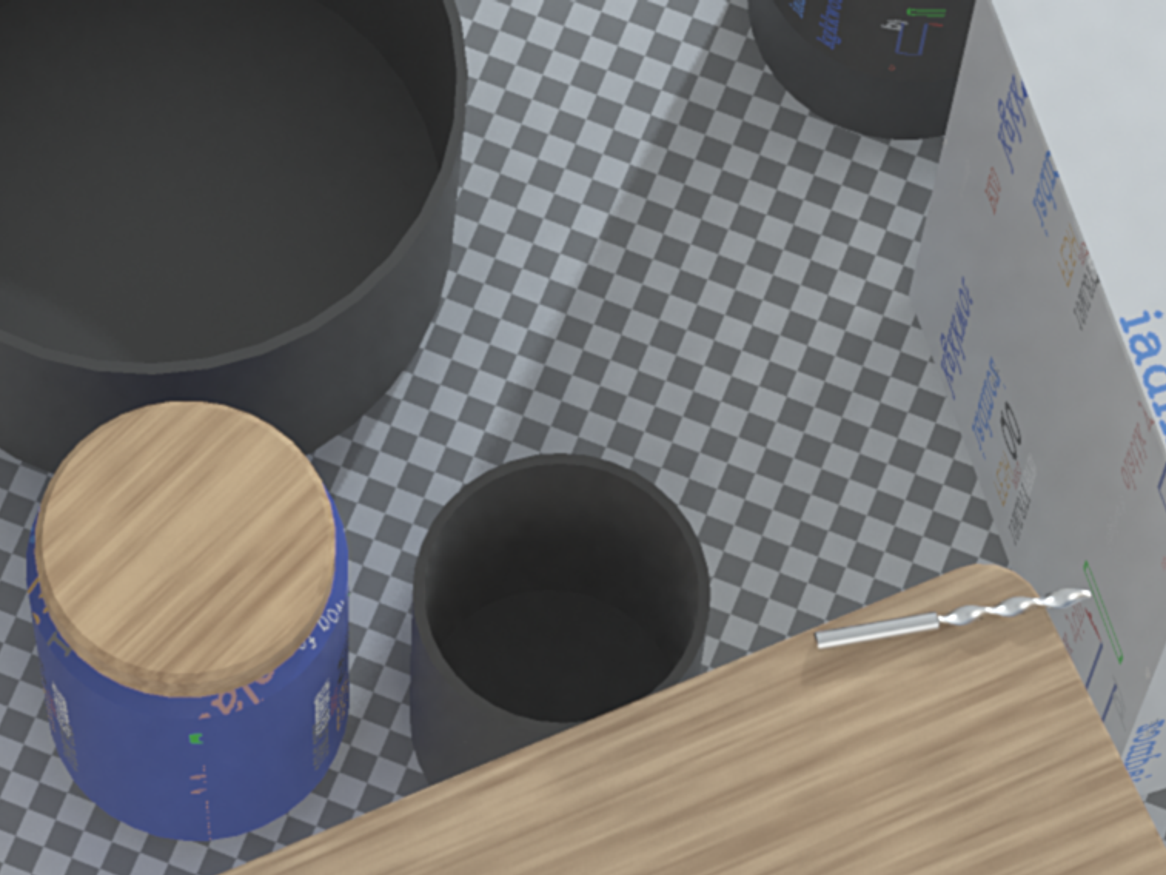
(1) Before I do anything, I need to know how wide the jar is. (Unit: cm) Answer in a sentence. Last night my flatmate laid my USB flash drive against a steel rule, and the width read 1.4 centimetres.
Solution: The true width of the jar is 8 centimetres.
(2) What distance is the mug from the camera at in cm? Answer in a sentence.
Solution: Measured from the camera, the mug is 159 centimetres away.
